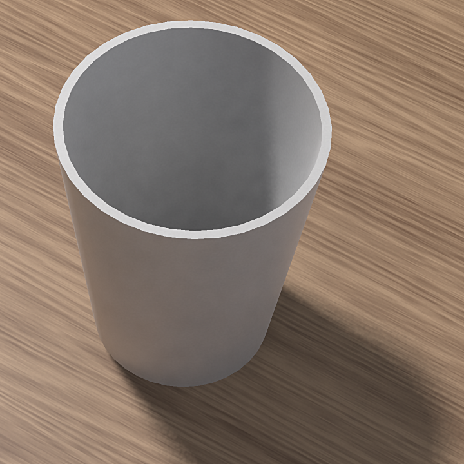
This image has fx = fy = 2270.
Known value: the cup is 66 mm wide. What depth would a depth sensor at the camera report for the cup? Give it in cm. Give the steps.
Physical span = 6.6 cm (your figure)
Edges: (57, 156), (298, 241)
Apparent span = sqrt((298 - 57)^2 + (241 - 156)^2) = 256 px
Depth = focal length * physical span / apparent span = 2270 * 6.6 / 256 = 58.5 cm
